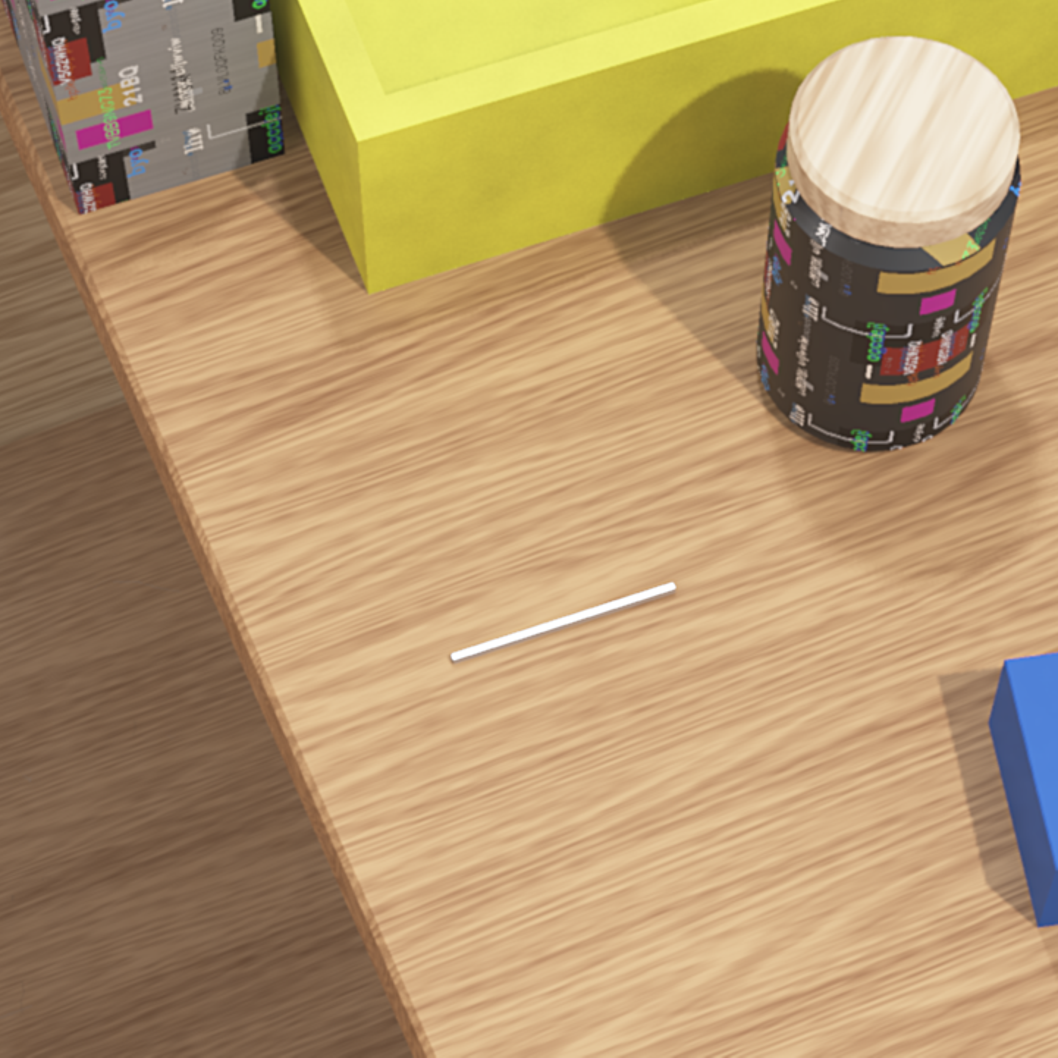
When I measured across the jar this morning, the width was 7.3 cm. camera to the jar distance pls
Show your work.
Actual size = 7.3 cm, as given
Edges: (769, 220), (1002, 266)
Apparent size = sqrt((1002 - 769)**2 + (266 - 220)**2) = 237 px
Focal length ~ 3500 px
Depth = focal length * actual size / apparent size = 3500 * 7.3 / 237 = 107.8 cm
